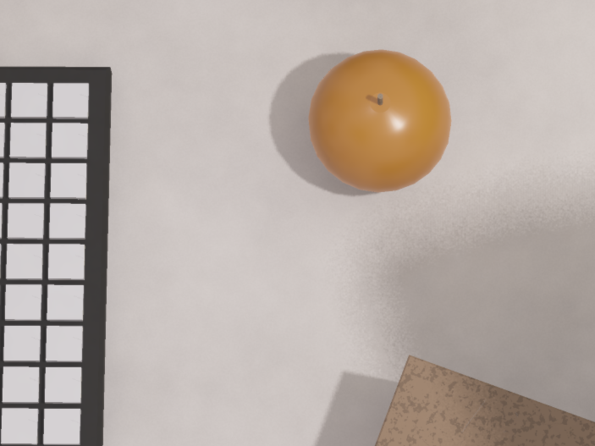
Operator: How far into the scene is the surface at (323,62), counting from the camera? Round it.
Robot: Maybe 1.7 meters.
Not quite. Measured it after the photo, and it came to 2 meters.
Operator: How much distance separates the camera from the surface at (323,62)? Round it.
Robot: It's 2 meters.
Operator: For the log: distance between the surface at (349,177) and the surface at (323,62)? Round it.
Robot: 0.1 meters
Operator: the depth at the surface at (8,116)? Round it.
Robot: 2 meters.
